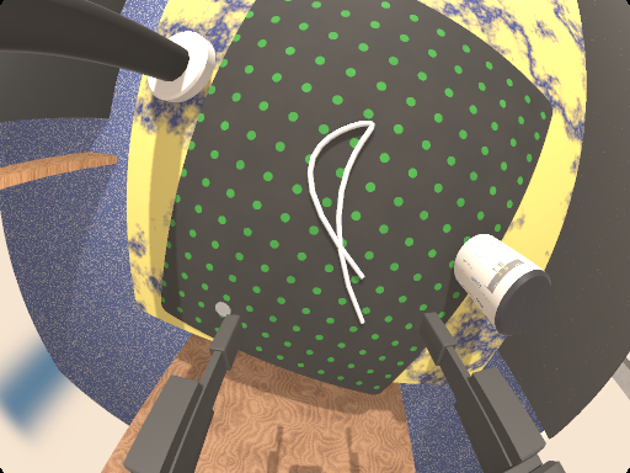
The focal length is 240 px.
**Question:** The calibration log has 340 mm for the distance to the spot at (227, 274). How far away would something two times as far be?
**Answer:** 680 mm.

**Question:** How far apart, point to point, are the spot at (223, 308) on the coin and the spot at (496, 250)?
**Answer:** 397 mm.

